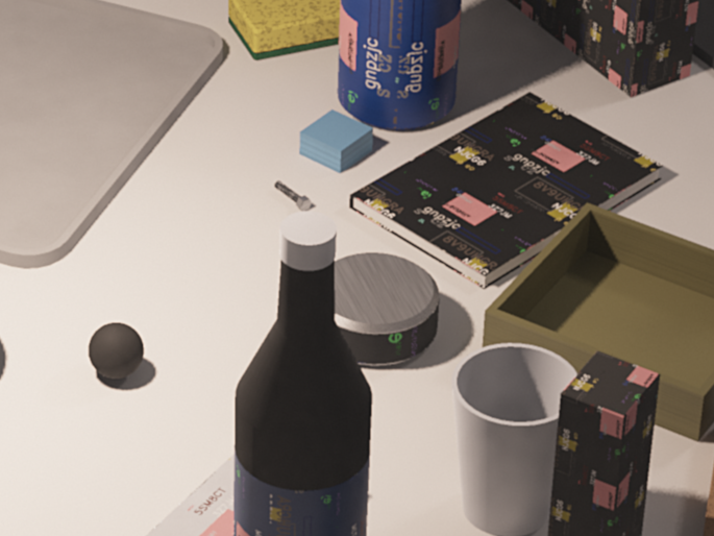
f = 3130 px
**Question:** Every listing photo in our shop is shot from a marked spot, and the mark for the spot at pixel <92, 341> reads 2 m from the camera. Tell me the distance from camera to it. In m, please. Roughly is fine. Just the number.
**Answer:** 2

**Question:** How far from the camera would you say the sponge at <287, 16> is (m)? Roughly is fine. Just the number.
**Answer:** 2.3

